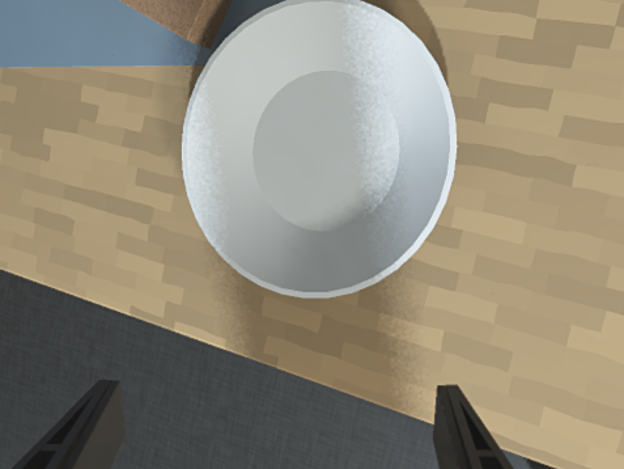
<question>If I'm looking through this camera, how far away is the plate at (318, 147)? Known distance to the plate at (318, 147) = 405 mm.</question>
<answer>405 mm</answer>
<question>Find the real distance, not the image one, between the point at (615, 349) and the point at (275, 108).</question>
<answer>237 mm</answer>
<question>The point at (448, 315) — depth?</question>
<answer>382 mm</answer>
